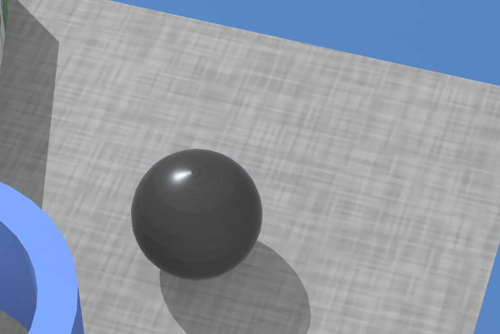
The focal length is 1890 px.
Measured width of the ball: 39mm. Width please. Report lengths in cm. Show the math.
Actual size = 3.9 cm (your figure)
No estimate is needed, so the answer is 3.9 cm.
